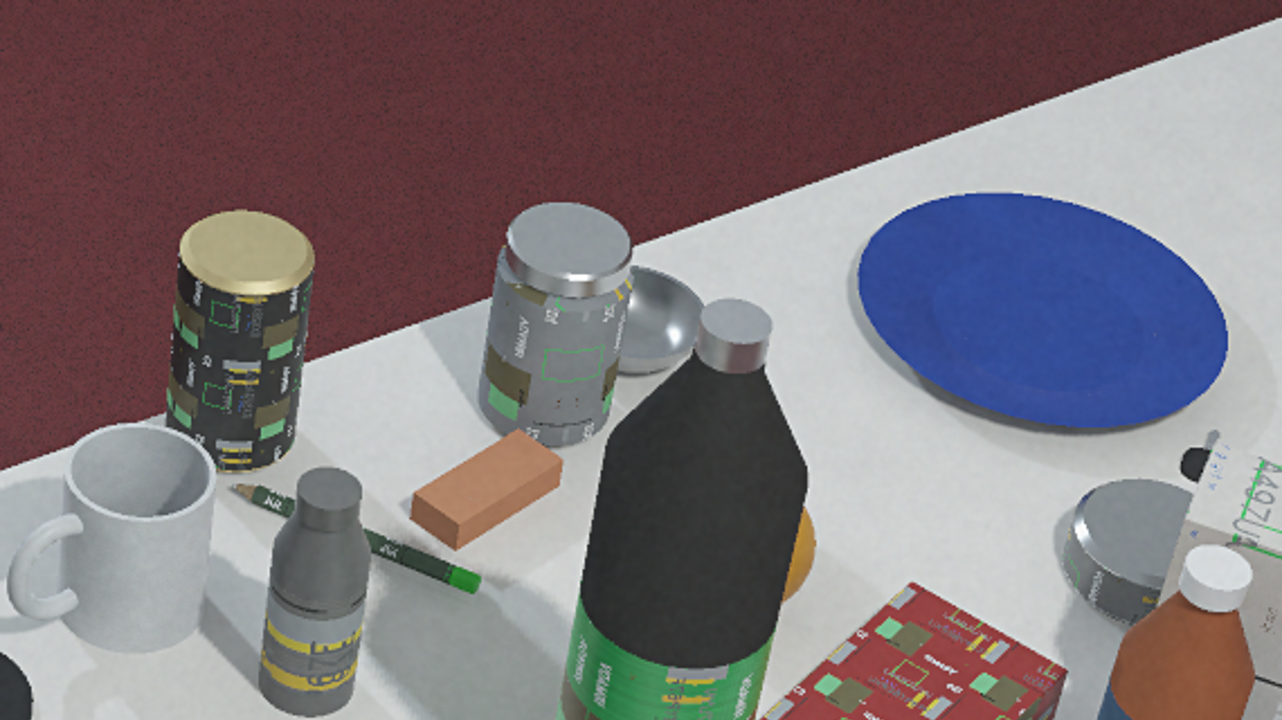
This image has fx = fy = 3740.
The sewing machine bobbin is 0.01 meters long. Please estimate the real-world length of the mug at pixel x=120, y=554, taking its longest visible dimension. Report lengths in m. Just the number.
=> 0.11
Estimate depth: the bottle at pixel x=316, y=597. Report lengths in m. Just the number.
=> 1.72
